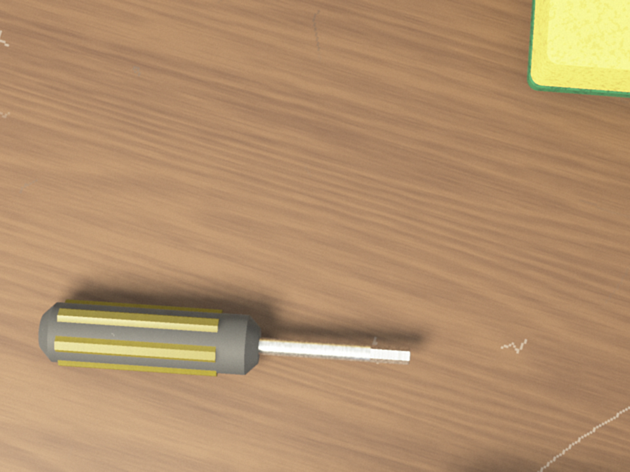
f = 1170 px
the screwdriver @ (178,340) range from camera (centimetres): 28.6
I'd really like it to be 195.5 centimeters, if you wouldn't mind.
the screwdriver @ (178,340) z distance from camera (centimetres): 28.6
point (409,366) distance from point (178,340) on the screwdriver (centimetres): 5.9
